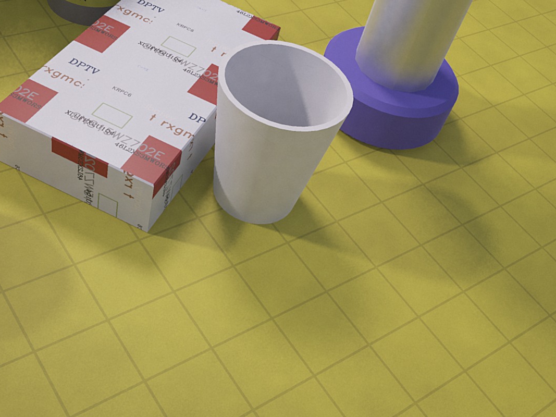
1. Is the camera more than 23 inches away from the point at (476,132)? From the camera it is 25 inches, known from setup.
yes
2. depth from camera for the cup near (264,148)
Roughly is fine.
approx. 17 inches
